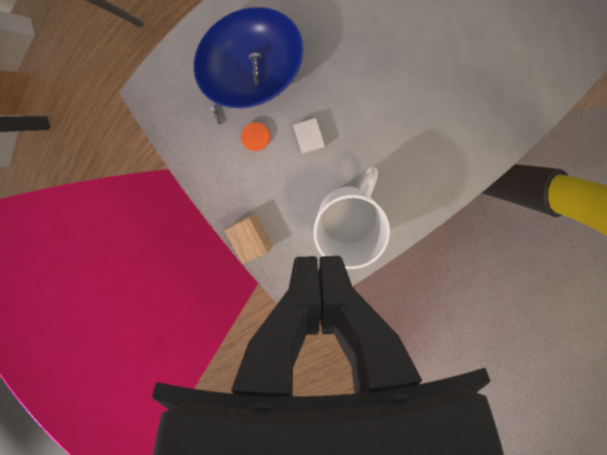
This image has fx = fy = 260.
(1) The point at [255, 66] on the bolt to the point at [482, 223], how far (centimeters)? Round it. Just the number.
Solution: 83
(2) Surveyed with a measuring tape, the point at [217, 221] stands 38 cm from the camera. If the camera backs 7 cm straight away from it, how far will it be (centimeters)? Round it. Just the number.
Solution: 45
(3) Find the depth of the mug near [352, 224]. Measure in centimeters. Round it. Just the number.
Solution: 35
